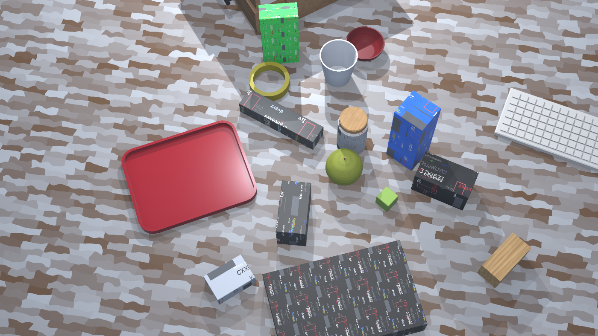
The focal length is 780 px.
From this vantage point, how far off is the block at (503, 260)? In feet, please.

5.3ft.

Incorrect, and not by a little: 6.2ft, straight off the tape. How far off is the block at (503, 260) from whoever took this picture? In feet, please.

6.2ft.

